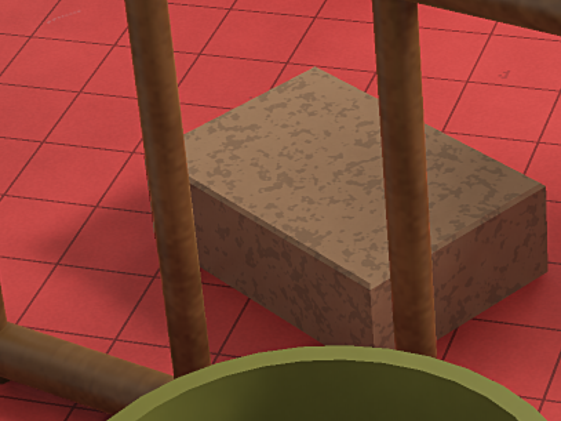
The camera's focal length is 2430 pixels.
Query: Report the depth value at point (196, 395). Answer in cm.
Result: 31.1
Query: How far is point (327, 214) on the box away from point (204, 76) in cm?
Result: 10.3
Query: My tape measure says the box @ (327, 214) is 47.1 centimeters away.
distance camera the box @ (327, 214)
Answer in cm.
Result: 47.1
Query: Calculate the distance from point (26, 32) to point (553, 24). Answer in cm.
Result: 25.7
